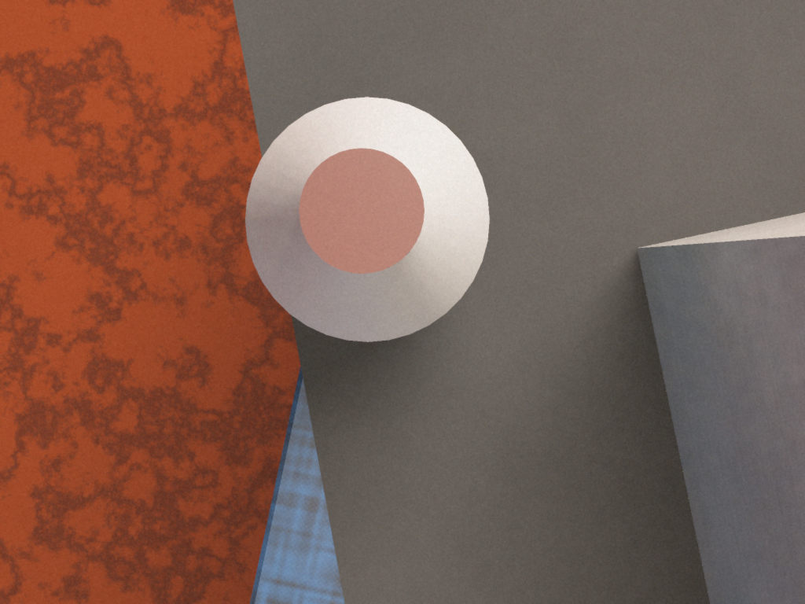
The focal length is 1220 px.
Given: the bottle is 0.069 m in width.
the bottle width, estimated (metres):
0.069
